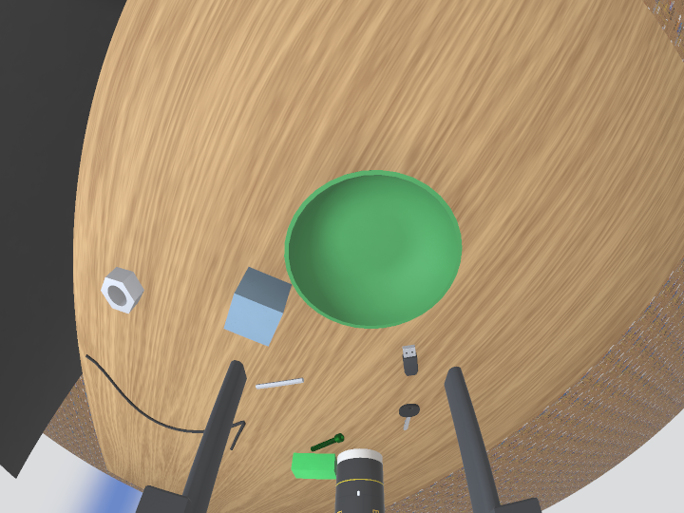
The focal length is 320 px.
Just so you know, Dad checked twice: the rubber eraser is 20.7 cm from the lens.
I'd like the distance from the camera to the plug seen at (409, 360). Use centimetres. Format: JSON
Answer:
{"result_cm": 29.6}
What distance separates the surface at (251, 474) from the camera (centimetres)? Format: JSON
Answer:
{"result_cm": 46.8}
